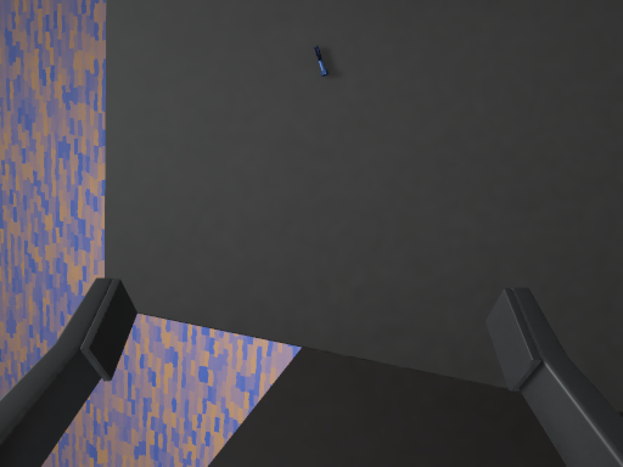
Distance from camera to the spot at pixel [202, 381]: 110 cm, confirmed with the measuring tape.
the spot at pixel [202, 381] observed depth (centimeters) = 110
